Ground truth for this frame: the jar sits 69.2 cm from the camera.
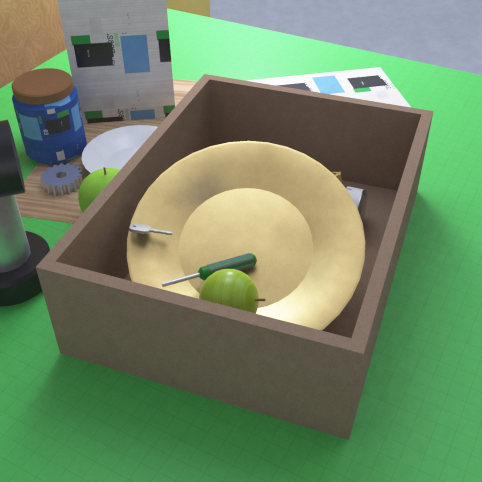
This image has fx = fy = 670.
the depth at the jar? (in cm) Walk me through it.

Depth ~ 69.2 cm (from the question)
So the depth is 69.2 cm.
